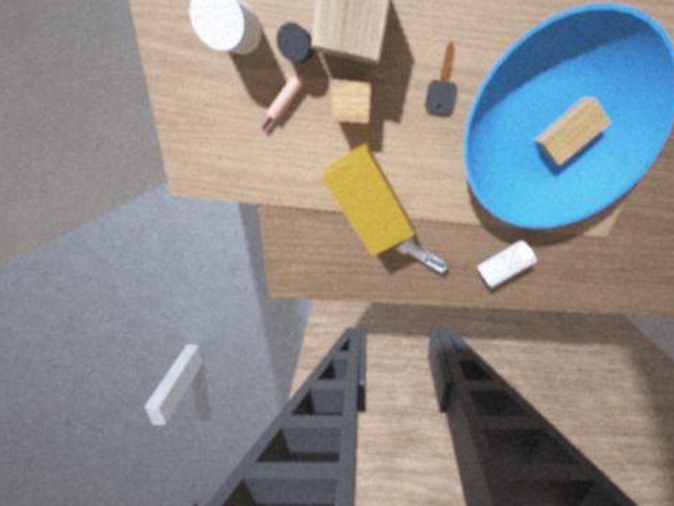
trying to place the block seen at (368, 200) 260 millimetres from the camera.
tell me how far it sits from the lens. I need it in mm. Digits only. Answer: 257
